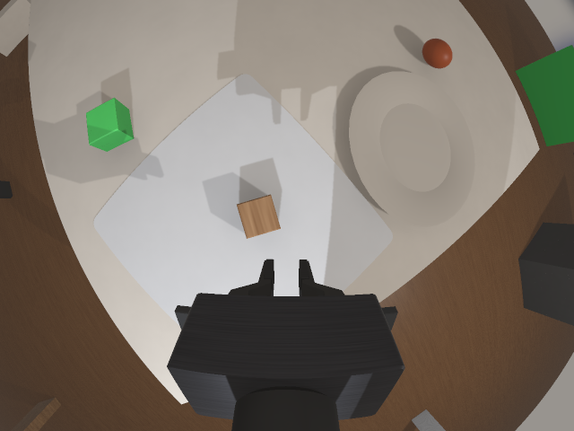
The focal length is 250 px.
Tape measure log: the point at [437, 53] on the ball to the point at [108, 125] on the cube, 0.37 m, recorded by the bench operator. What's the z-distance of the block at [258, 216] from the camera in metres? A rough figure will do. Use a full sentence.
Seen from the camera, the block at [258, 216] lies at a depth of 0.21 m.

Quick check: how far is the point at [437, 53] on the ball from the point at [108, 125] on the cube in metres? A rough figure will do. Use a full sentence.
The segment joining the point at [437, 53] on the ball and the point at [108, 125] on the cube has a length of 0.37 m.

